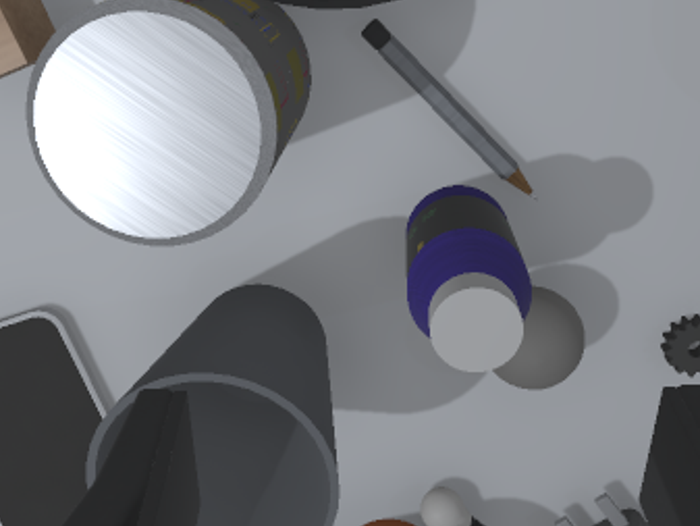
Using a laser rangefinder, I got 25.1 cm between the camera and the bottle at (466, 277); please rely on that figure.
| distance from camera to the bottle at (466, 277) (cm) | 25.1 |
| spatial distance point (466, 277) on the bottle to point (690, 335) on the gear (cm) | 12.7 |
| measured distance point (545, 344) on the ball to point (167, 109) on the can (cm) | 15.9 |
